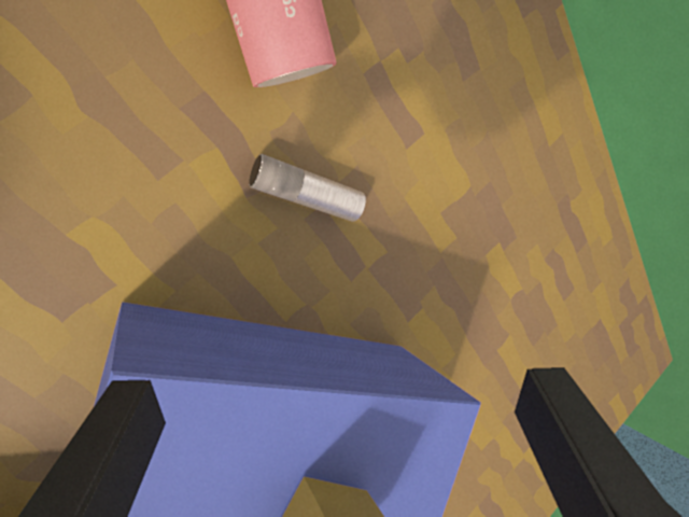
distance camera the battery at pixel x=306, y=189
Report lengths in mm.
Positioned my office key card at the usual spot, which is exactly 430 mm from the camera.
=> 169 mm
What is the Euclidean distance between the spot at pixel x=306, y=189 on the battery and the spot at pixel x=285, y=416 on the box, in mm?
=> 88 mm
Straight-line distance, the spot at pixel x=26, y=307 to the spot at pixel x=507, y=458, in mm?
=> 299 mm
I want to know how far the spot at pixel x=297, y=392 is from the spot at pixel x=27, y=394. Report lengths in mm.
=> 106 mm
